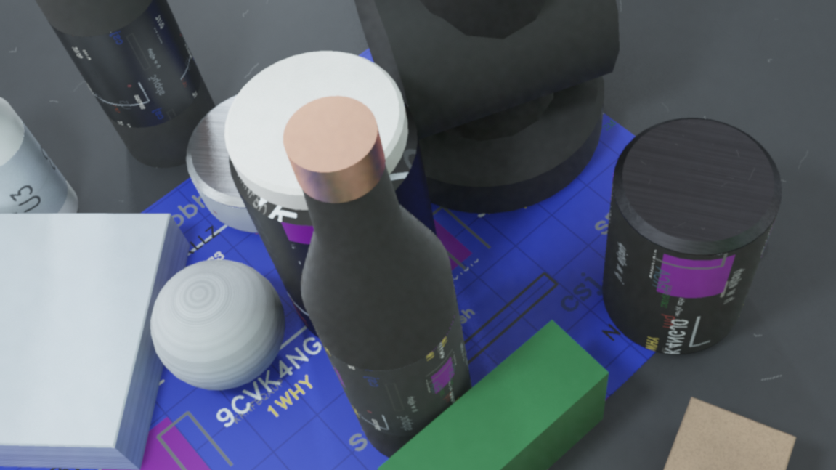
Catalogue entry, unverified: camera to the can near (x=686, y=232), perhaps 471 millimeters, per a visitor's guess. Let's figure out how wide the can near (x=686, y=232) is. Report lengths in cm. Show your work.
Distance from the camera ≈ 43.8 cm
Edge pixels: (609, 207), (758, 263)
Size in pixels = √((758 - 609)² + (263 - 207)²) = 159 px
Focal length ≈ 970 px
Actual size = distance from the camera × size in pixels / focal length = 43.8 × 159 / 970 = 7.2 cm
